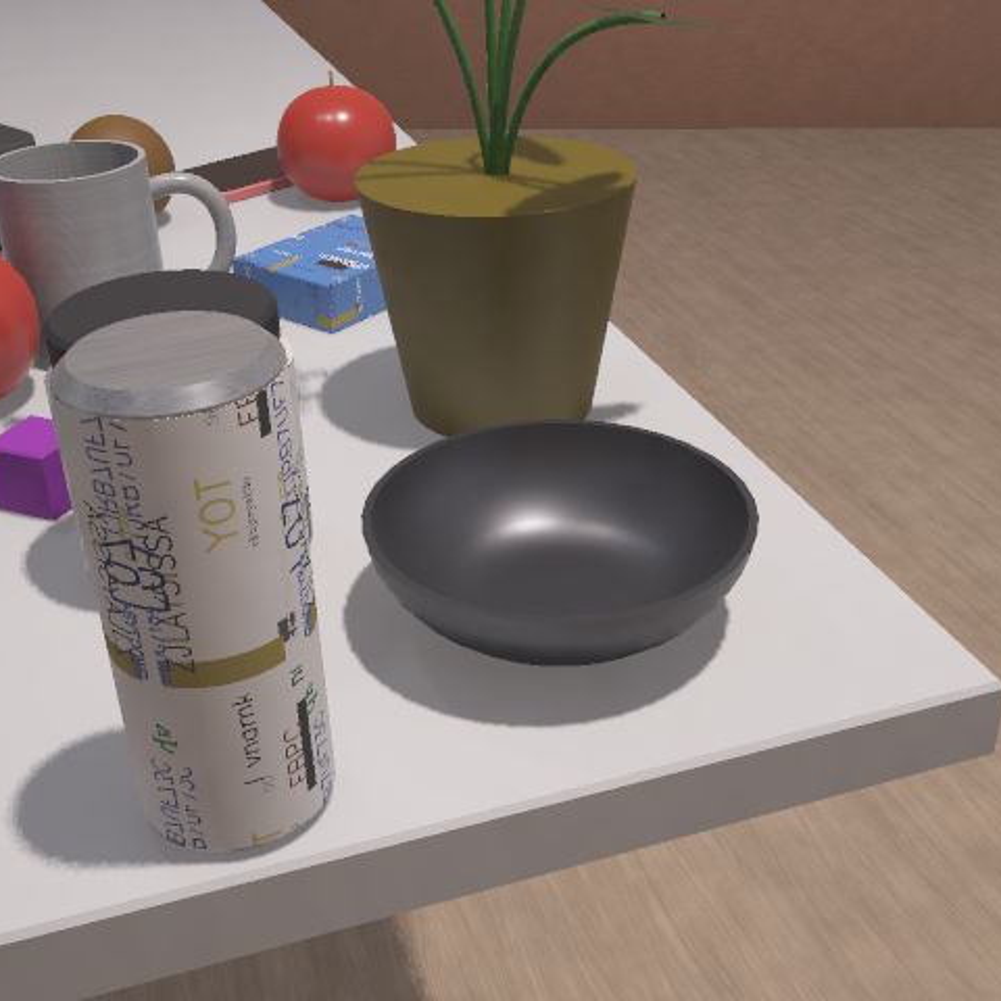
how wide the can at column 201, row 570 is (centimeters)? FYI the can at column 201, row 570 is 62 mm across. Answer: 6.2 cm
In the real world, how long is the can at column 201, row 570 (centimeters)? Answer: approx. 17 cm
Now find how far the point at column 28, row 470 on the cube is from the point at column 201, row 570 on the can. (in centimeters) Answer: approx. 27.1 cm
